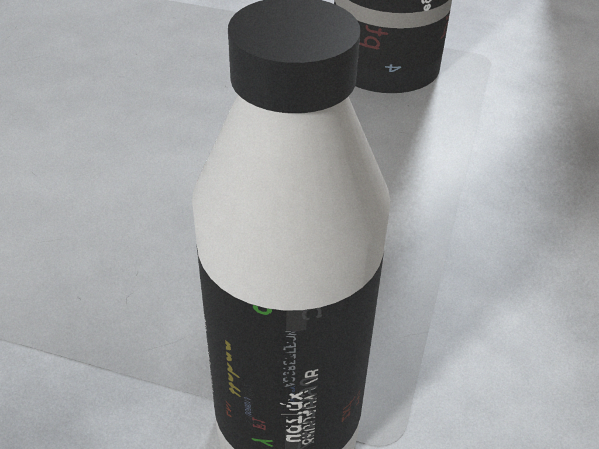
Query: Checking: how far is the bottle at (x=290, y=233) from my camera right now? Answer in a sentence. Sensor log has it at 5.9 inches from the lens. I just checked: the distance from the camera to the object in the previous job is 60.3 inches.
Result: Seen from the camera, the bottle at (x=290, y=233) lies at a depth of 5.9 inches.
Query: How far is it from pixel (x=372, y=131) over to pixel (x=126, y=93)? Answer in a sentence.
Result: Between pixel (x=372, y=131) and pixel (x=126, y=93), the distance is 4.9 inches.
